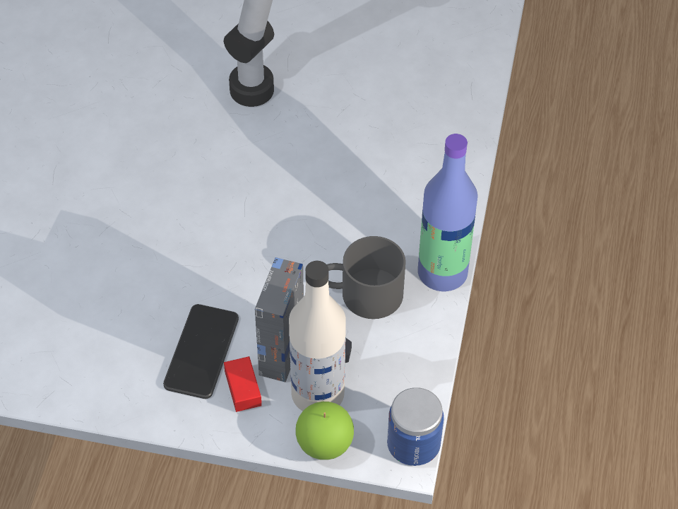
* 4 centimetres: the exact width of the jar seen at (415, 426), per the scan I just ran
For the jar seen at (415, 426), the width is 4 centimetres.
